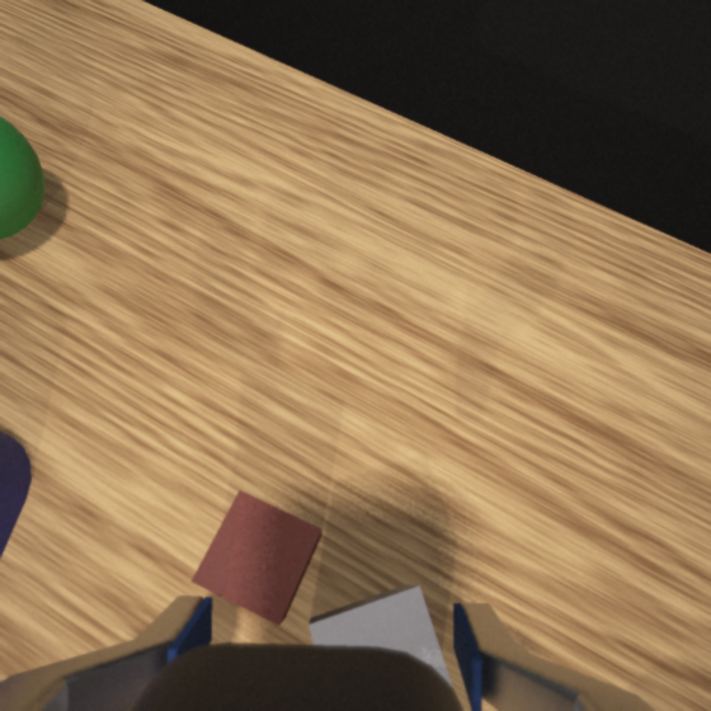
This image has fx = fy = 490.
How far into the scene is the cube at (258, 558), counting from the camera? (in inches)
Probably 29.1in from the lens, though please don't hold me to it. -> About 6in.
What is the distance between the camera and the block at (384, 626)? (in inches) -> About 5.9in.
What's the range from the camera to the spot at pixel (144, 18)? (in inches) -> About 11.8in.
